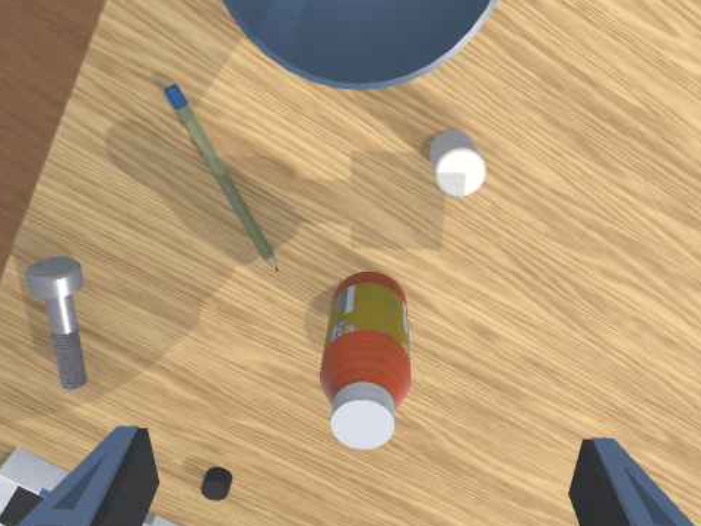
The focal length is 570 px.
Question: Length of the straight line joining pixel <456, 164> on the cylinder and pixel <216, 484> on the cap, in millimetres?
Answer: about 300 millimetres

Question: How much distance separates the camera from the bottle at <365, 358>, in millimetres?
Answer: about 282 millimetres

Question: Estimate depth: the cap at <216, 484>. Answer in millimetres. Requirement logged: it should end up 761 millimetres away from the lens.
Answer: about 427 millimetres

